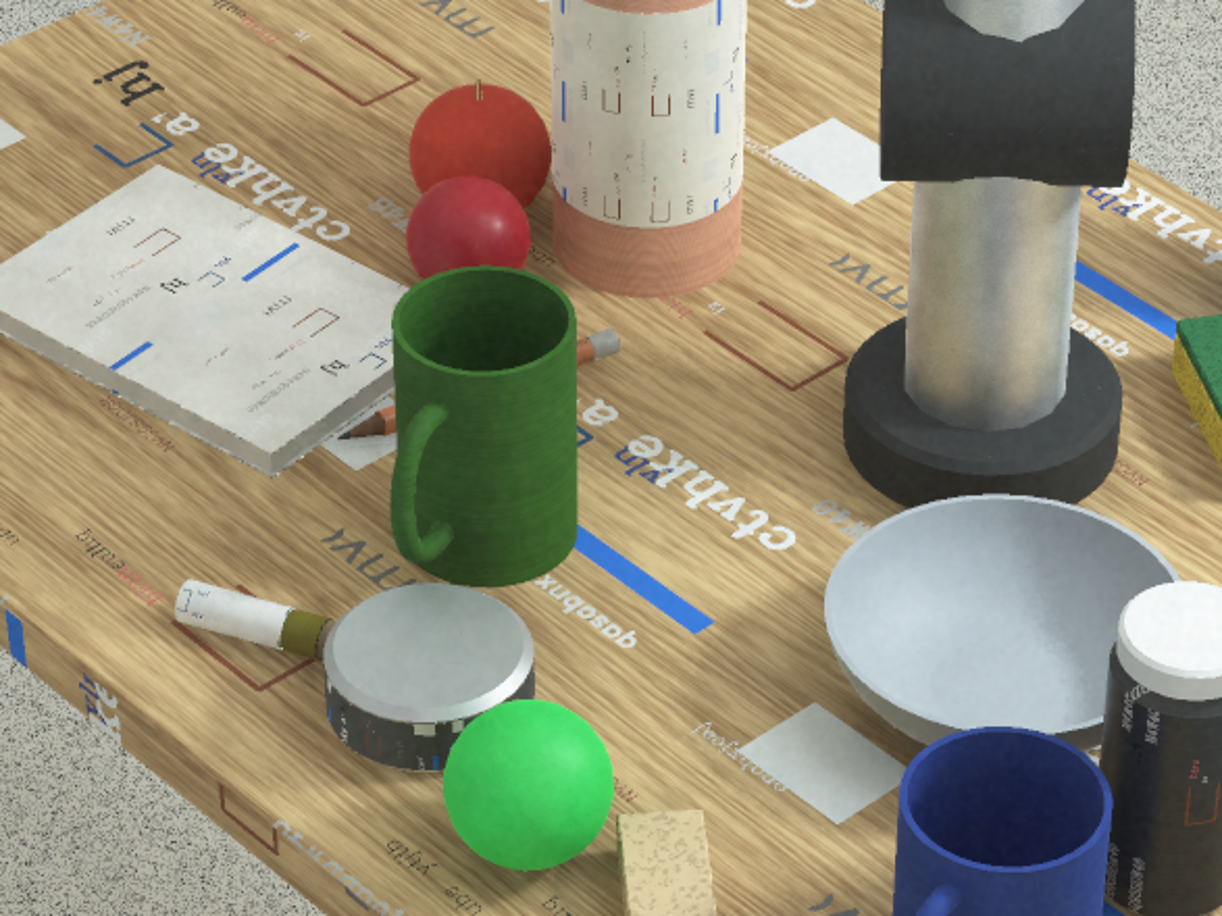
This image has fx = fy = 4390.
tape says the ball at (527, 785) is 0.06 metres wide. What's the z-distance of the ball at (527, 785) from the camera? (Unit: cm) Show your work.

Physical size = 6.0 cm (from the question)
Edge pixels: (444, 784), (613, 784)
Size in pixels = 613 - 444 = 169 px
Depth = focal length * physical size / size in pixels = 4390 * 6.0 / 169 = 155.9 cm
